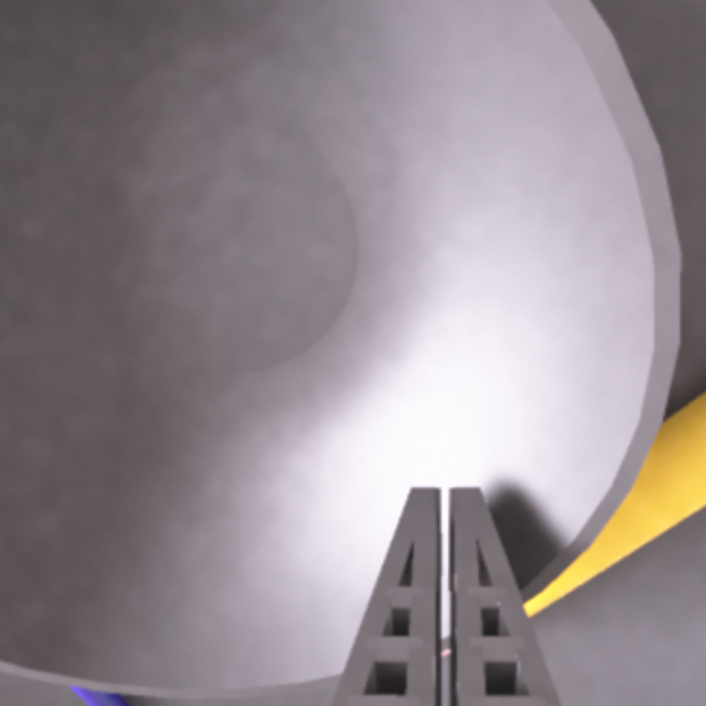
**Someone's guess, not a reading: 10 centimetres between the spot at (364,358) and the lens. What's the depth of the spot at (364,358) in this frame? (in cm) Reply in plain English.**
The camera is 13.8 cm from the spot at (364,358).

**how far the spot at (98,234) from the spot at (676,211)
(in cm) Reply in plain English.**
Around 9.9 cm, point to point.

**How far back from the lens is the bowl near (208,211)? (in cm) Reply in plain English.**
Looks like 12.5 cm.

